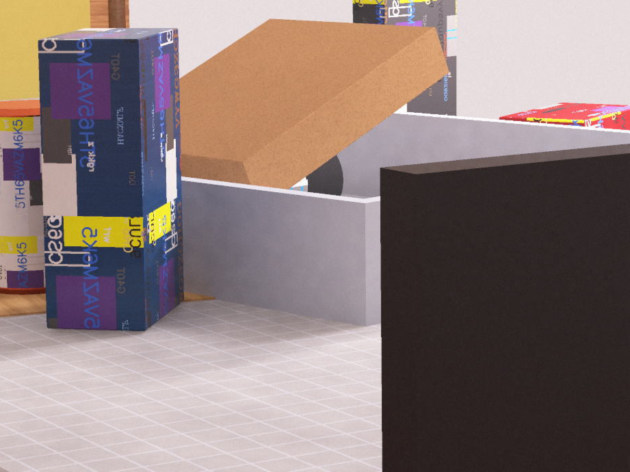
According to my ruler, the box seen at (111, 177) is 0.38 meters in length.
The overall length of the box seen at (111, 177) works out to 0.38 meters.
